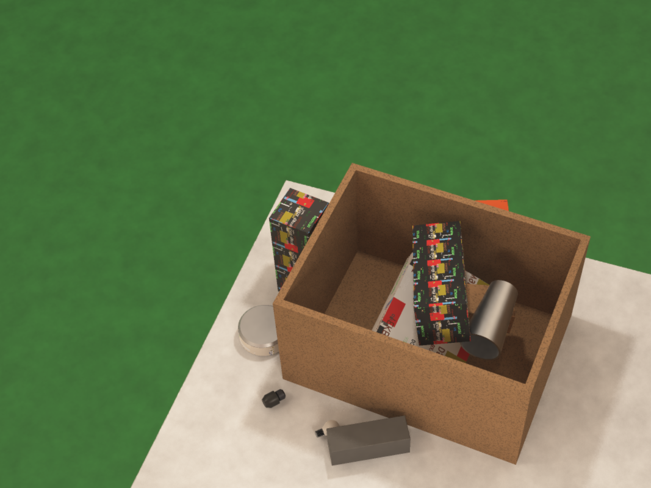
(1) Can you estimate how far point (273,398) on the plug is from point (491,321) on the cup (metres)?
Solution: 0.37 m.
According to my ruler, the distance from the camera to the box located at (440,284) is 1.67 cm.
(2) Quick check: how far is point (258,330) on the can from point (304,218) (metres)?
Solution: 0.21 m.
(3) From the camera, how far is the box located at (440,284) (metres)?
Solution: Roughly 1.67 m. The 1.67 cm figure must have the wrong number or unit.
